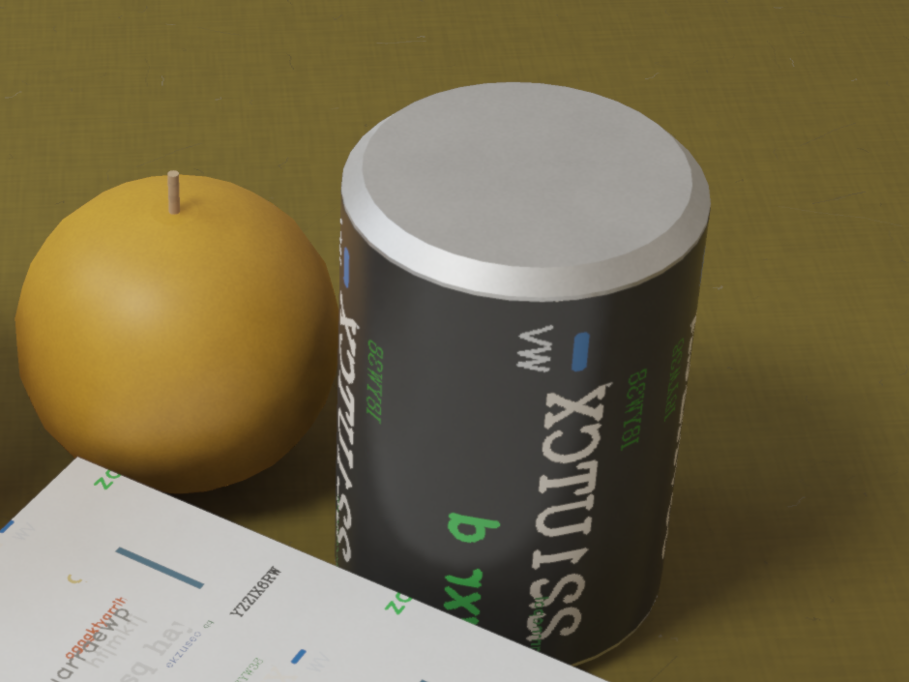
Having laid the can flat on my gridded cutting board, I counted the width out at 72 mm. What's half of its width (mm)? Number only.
36
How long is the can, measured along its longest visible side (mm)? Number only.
114
